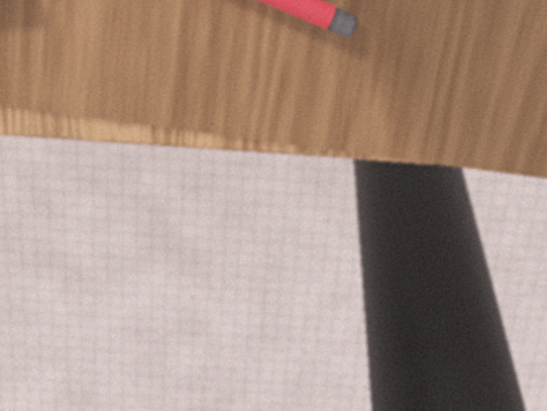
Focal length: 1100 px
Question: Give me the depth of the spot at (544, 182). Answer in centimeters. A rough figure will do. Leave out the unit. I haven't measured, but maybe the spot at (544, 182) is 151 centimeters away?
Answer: 137

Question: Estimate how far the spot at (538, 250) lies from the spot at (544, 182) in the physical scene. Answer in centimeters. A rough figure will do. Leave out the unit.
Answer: 10

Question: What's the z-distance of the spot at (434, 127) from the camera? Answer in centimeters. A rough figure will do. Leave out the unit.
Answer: 41

